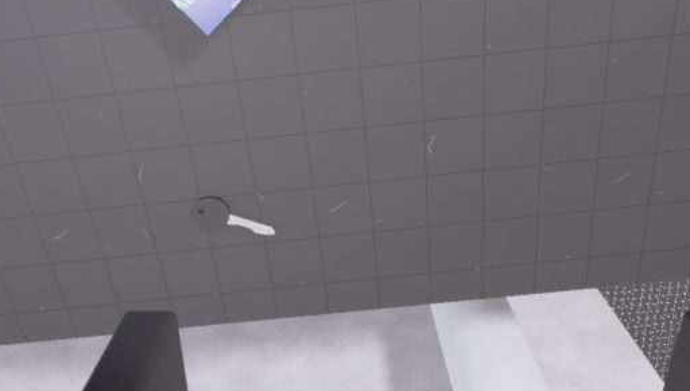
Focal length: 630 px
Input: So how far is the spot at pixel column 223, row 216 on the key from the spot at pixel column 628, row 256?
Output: 0.284 m
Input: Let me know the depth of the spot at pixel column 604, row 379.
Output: 0.74 m
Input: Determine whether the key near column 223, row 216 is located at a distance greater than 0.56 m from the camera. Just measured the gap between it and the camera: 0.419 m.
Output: no
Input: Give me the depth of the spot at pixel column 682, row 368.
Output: 0.083 m
